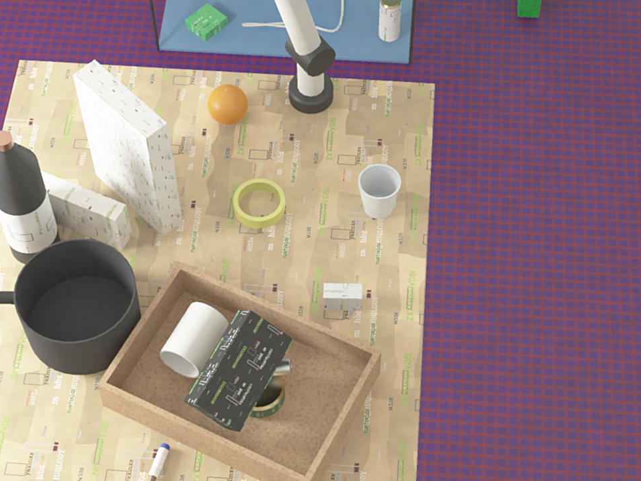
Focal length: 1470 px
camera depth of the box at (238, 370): 2.31 meters
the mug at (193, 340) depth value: 2.39 meters
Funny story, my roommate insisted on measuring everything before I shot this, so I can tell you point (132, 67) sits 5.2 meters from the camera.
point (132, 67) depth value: 5.2 meters
